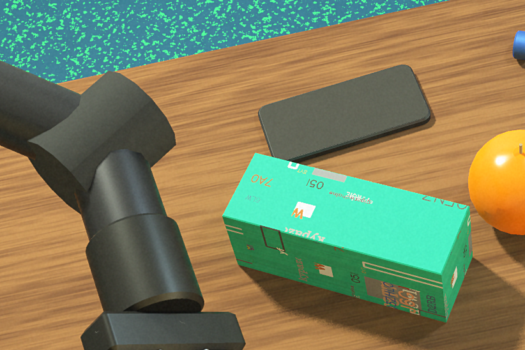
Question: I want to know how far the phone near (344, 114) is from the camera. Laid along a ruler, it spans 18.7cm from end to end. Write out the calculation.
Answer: Physical size ≈ 18.7 cm (given)
Edges: (266, 138), (421, 91)
Size in the image = √((421 − 266)² + (138 − 91)²) = 162 px
Focal length ≈ 1340 px
Depth = focal length × physical size ÷ size in the image = 1340 × 18.7 ÷ 162 = 154.7 cm
